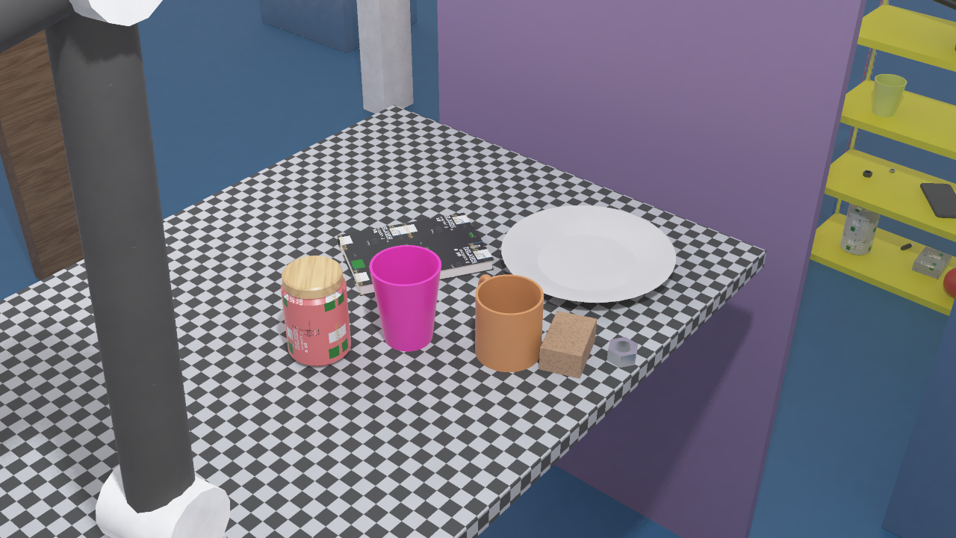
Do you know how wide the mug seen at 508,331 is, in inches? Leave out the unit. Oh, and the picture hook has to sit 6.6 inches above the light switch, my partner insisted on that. 3
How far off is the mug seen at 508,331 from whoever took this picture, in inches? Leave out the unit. 46.4
